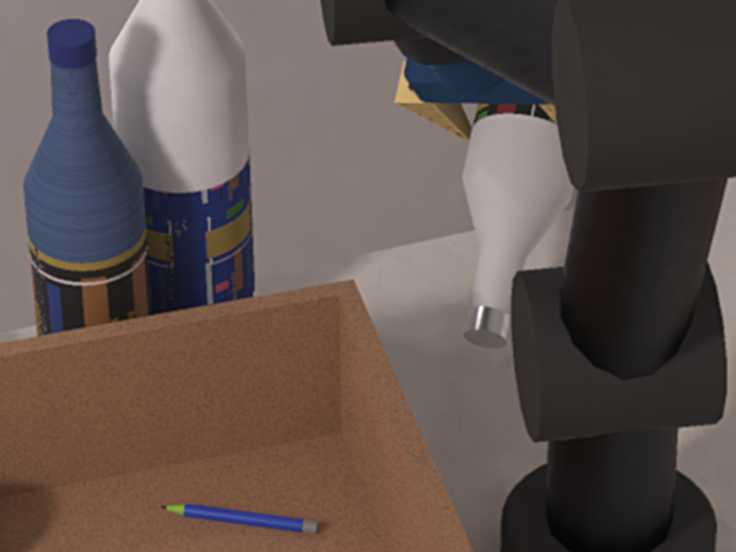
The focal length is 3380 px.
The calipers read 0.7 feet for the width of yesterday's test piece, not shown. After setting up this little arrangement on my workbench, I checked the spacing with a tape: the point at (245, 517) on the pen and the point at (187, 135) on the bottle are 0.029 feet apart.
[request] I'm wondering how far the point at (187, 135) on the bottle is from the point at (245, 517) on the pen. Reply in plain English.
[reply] That 0.029 feet doesn't fit this picture. I'd estimate 0.8 feet.
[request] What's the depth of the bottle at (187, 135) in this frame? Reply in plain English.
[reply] About 7.1 feet.
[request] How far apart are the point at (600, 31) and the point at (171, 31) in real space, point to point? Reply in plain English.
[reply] approx 1.5 feet
